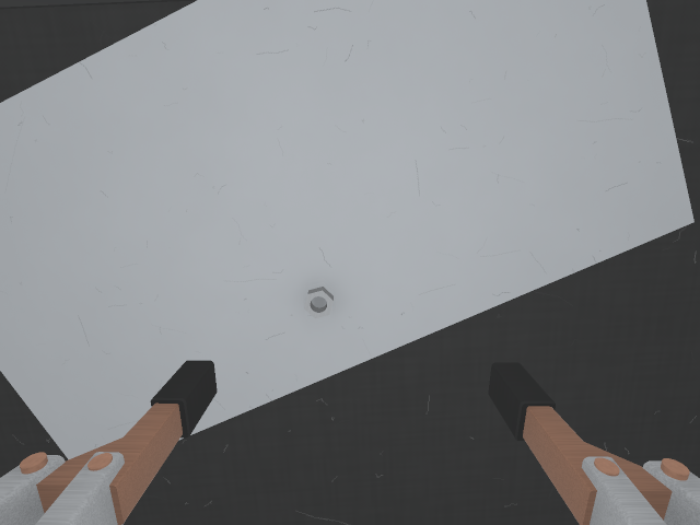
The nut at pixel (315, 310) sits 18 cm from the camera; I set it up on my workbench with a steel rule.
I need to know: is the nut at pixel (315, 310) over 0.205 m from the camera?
No
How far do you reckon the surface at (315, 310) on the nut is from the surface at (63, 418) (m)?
Around 0.16 m
